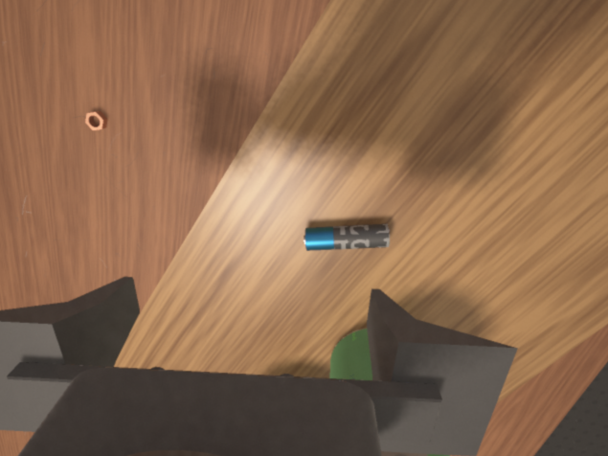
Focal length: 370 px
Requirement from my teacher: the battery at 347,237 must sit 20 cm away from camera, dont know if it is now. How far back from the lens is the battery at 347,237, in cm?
22.1 cm.
